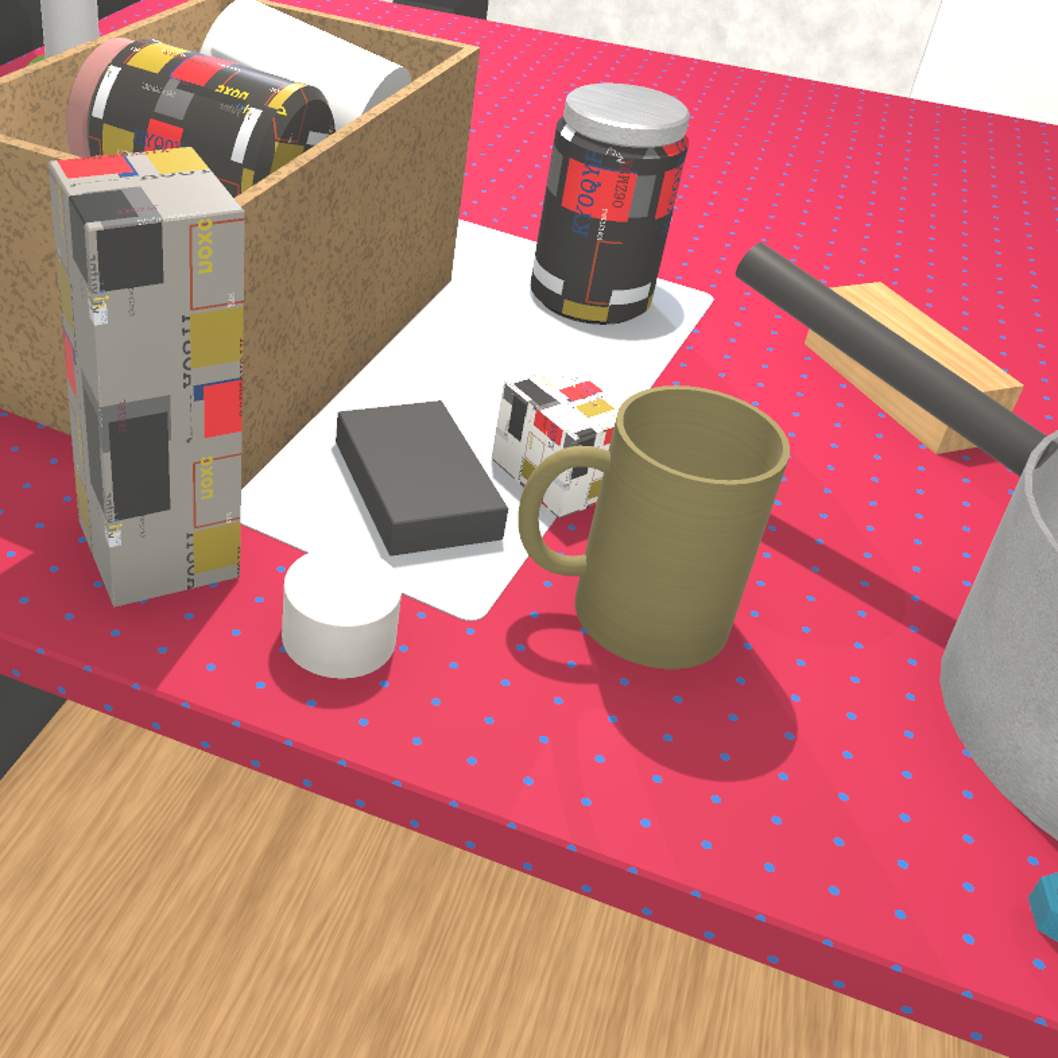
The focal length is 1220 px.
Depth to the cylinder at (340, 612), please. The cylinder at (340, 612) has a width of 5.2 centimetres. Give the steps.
Actual size = 5.2 cm (given)
Edges: (284, 610), (398, 614)
Size in the image = √((398 − 284)² + (614 − 610)²) = 114 px
Depth = focal length × actual size / size in the image = 1220 × 5.2 / 114 = 55.6 cm
